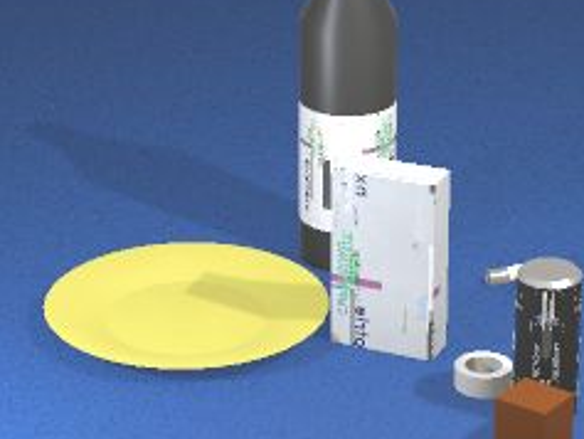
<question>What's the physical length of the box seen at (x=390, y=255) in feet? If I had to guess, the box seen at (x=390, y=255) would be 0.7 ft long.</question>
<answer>0.6 ft</answer>
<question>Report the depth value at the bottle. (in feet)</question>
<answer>8.1 ft</answer>
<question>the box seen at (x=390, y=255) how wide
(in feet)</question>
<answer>0.3 ft</answer>
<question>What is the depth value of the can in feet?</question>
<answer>7.3 ft</answer>
